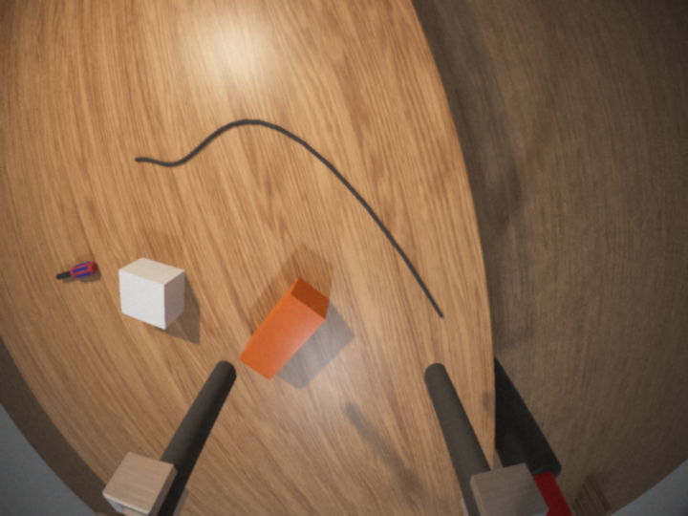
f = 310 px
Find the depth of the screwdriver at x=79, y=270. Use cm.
roughly 26.1 cm
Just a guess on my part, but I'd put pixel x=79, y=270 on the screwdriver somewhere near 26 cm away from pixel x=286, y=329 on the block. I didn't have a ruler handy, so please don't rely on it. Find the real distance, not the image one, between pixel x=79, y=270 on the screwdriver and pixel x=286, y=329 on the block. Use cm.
roughly 25.5 cm
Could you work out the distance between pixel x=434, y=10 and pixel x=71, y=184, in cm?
roughly 110.8 cm
